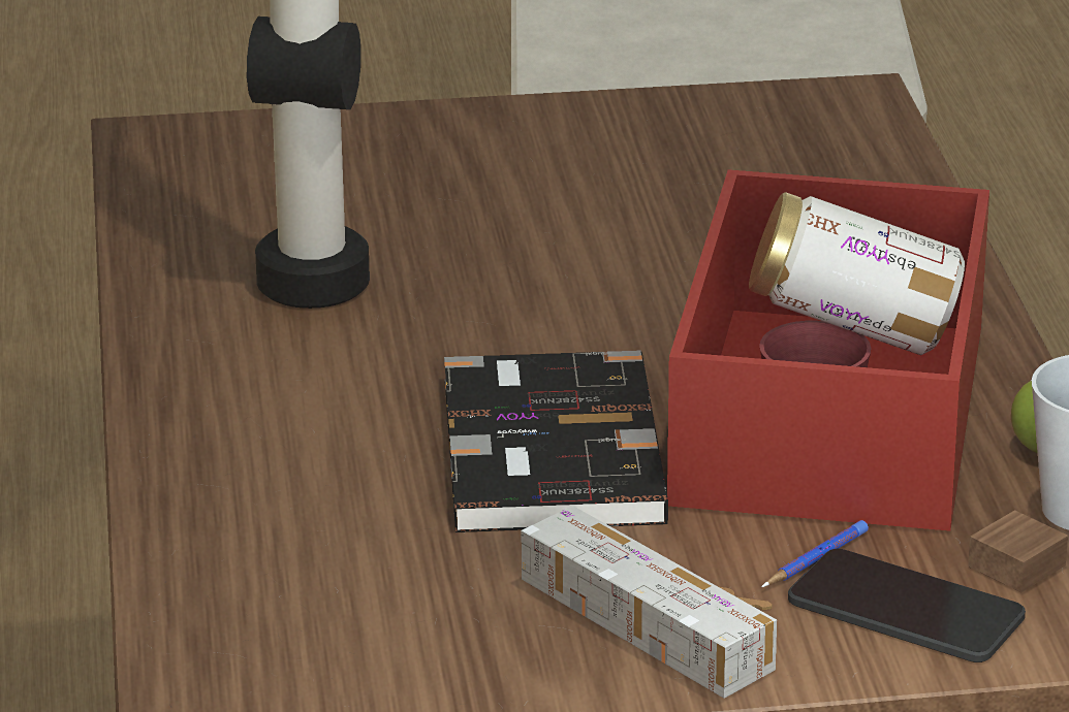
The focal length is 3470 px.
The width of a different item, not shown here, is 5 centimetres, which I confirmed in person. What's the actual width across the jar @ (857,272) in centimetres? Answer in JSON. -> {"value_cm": 8}
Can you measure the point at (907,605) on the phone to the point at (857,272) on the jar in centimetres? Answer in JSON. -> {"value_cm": 26}
